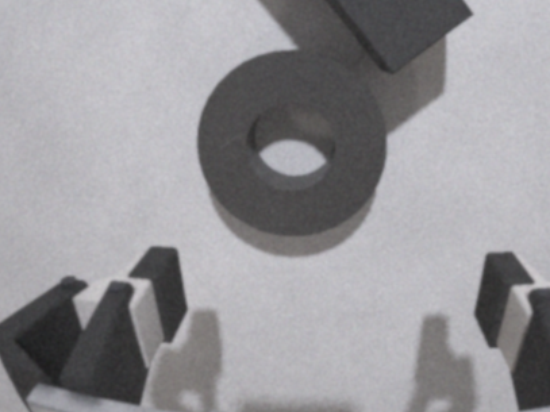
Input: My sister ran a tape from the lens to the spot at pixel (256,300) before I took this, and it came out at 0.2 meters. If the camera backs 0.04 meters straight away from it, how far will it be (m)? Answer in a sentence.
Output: Going by the figure you gave, it's 0.24 meters.
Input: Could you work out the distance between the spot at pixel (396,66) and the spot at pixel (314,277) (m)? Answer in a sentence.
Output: It comes to 0.104 meters.
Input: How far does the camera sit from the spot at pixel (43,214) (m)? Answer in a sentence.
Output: That's 0.199 meters.
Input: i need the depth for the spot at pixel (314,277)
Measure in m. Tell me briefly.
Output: 0.192 meters from the camera.
